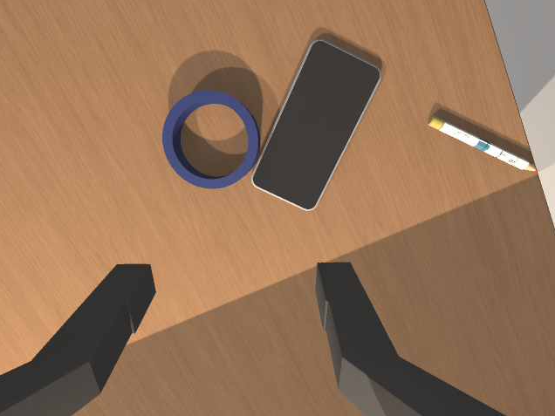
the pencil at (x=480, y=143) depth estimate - 31 cm
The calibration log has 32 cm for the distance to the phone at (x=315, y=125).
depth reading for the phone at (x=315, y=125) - 32 cm
